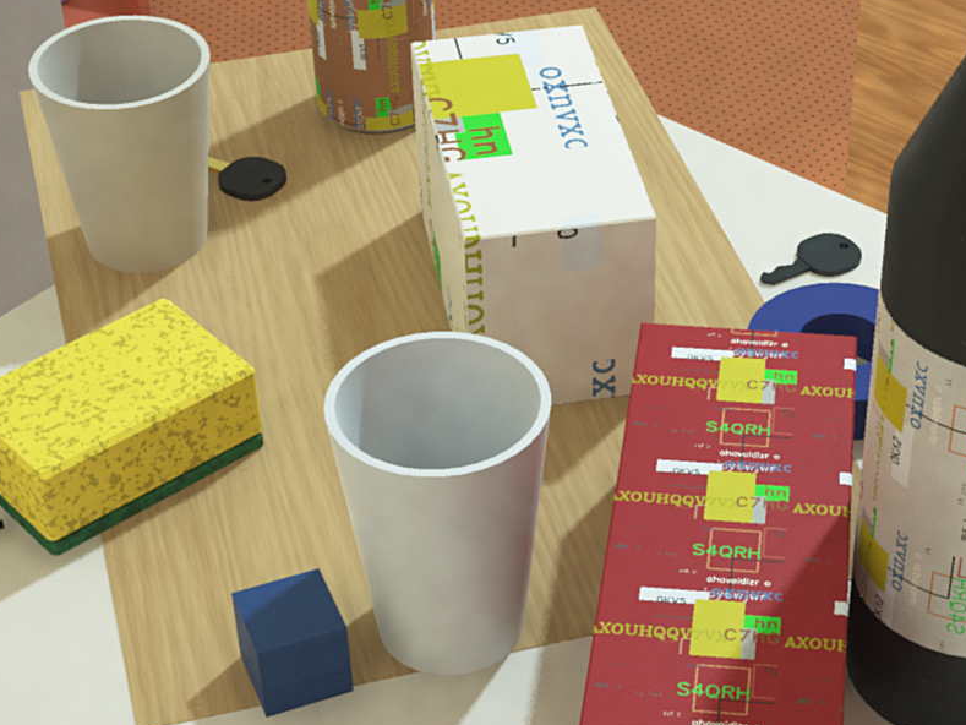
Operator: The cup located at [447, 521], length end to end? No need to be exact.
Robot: Approximately 11 cm.
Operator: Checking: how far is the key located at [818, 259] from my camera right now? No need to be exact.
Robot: Approximately 91 cm.
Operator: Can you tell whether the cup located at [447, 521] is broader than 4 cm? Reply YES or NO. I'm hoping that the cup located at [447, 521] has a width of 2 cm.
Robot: YES.
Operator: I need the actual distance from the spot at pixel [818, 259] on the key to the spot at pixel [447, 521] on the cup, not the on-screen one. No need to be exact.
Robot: Approximately 28 cm.
